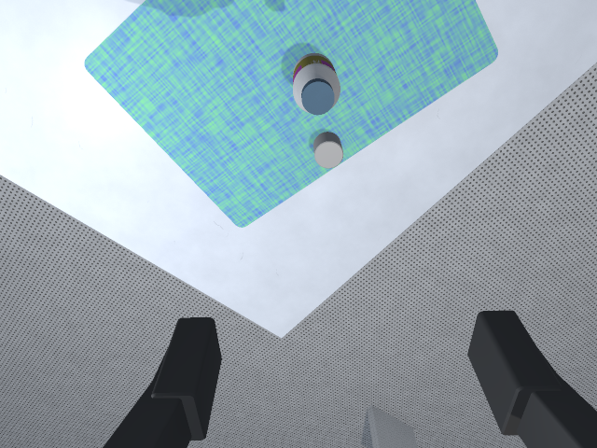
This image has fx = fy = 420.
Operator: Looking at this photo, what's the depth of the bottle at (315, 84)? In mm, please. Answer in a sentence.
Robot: I'd say 373 mm.
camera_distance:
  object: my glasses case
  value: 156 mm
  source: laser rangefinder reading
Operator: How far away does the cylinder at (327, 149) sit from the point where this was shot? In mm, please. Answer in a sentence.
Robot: It's about 473 mm away.
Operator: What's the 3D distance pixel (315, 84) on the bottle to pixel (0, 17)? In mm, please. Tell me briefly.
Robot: Around 340 mm, point to point.
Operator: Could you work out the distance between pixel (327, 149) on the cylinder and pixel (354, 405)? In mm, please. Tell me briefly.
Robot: 1868 mm
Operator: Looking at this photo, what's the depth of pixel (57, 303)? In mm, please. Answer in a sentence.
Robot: It's about 1695 mm away.
